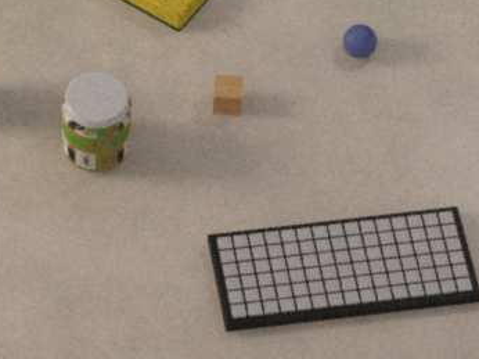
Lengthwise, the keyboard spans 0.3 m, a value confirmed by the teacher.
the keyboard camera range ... 3.32 m
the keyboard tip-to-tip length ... 0.3 m
